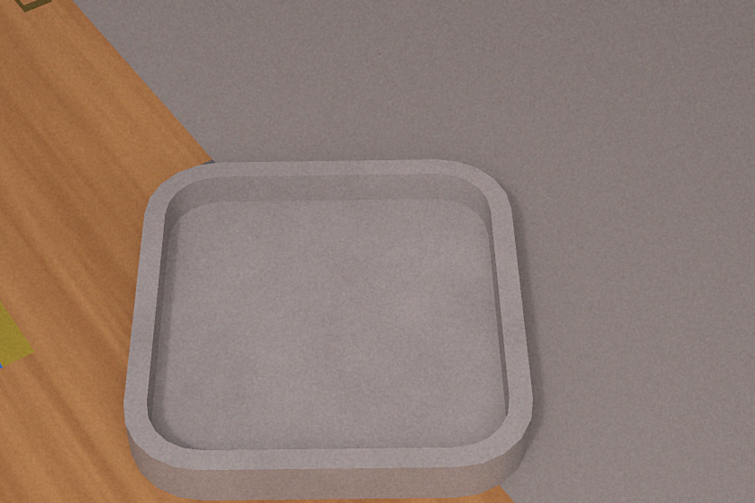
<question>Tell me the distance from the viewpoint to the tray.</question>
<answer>Its depth is about 38.3 centimeters.</answer>
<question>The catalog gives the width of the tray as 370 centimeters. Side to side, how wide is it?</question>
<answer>It looks closer to 9.7 centimeters, so I'd double-check that 370 centimeters.</answer>
